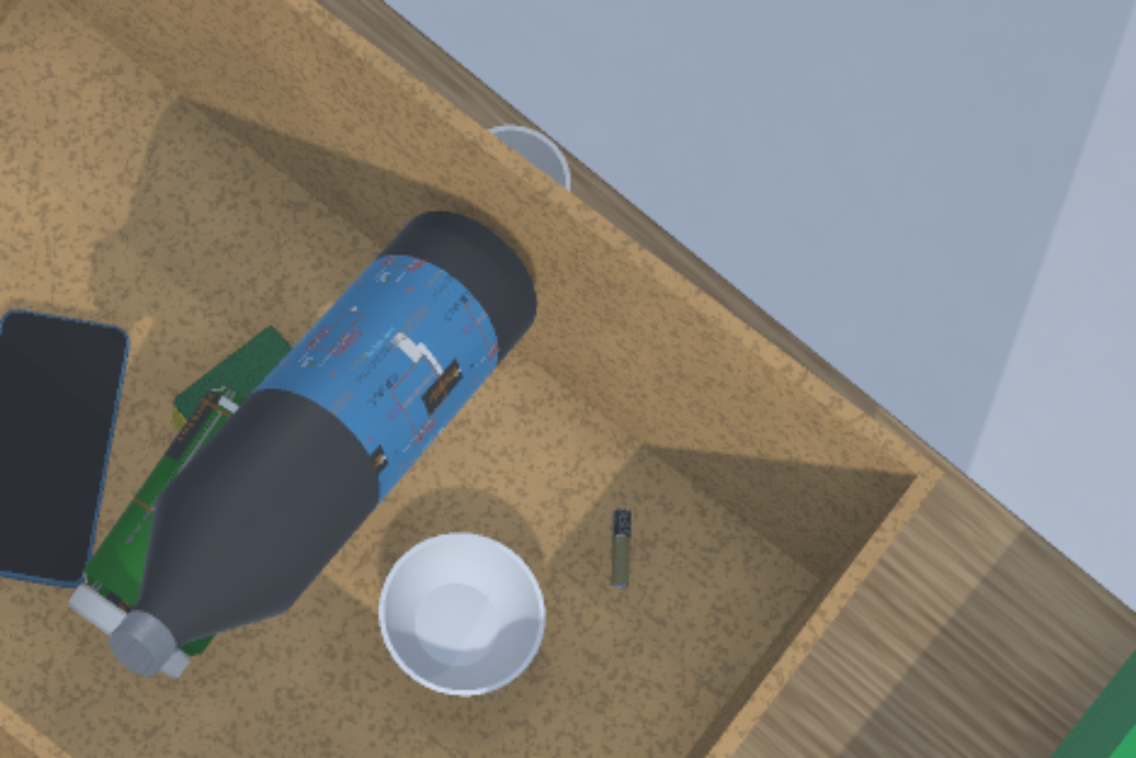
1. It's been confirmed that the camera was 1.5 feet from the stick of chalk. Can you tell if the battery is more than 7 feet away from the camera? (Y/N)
N.
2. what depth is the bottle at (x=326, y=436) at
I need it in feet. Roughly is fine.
Around 5 feet.
